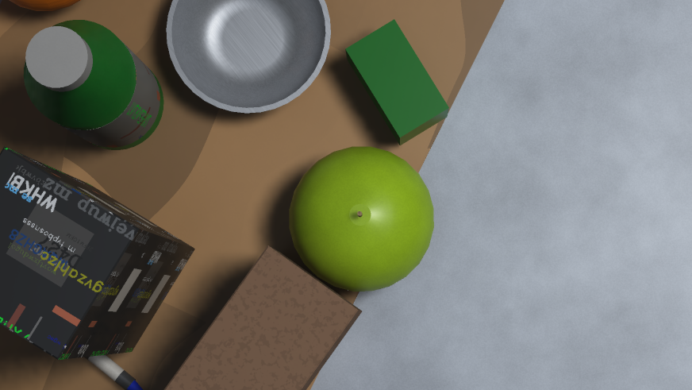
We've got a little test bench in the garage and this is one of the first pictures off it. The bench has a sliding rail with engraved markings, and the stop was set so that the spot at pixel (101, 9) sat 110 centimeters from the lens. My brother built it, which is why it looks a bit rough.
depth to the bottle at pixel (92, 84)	93.3 centimeters
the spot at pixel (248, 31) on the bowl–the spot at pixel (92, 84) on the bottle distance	18.3 centimeters
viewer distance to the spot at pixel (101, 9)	110 centimeters
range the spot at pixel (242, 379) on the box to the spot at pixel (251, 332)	2.8 centimeters
